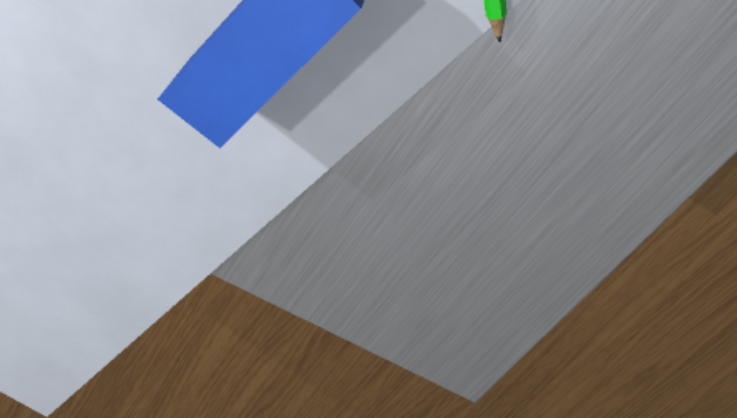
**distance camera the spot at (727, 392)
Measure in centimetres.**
150.9 cm

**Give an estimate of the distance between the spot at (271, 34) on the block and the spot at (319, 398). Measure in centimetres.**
141.2 cm

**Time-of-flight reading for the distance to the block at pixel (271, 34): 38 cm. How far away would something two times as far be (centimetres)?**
76 cm

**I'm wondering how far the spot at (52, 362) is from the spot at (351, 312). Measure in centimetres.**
23.2 cm

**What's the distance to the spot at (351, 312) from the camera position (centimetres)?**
54.6 cm

